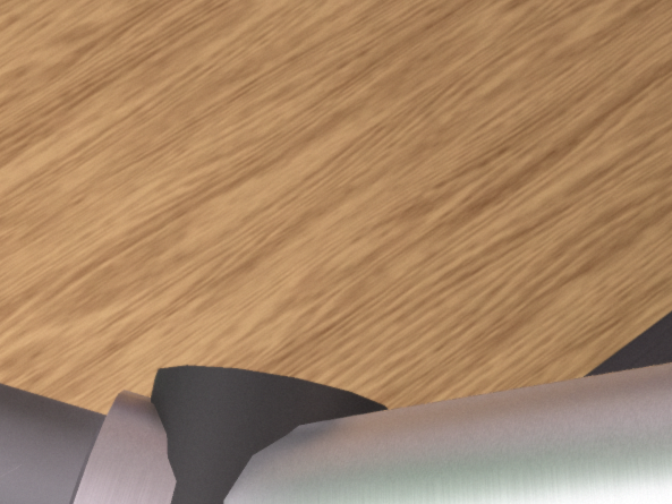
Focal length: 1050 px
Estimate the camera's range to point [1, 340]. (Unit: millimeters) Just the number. 1620
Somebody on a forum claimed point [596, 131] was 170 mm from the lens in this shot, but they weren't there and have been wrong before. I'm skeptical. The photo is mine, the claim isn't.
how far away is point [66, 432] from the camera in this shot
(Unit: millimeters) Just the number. 426
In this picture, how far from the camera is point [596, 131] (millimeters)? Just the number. 1722
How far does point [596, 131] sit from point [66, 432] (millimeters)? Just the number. 1430
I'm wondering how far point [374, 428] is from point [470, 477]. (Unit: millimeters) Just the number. 59
